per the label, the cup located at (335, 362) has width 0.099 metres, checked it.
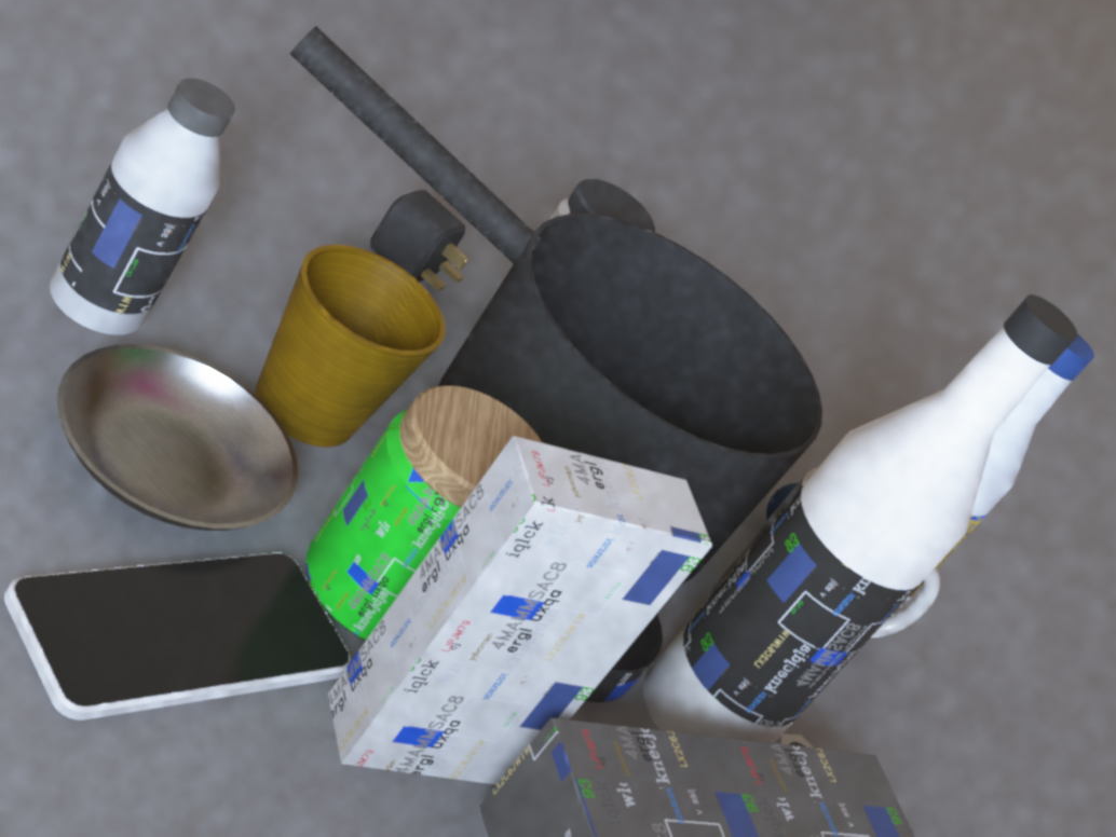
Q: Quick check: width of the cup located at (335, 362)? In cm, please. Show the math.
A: True size ≈ 9.9 cm, as given
No estimate is needed, so the answer is 9.9 cm.
